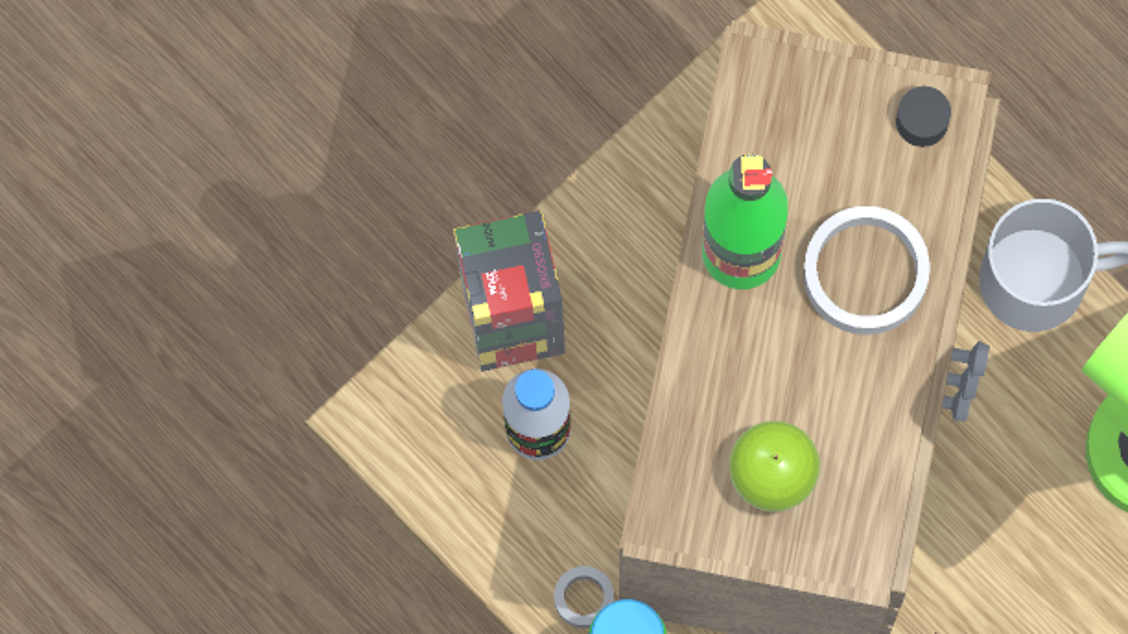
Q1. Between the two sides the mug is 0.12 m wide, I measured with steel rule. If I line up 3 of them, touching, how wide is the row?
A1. Going by the figure you gave, it's 0.36 m.

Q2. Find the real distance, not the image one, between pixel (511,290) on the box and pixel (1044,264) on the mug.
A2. It comes to 0.55 m.

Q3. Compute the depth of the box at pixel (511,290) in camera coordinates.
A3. The camera is 4 m from the box at pixel (511,290).

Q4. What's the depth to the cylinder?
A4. Depth: 3.93 m.

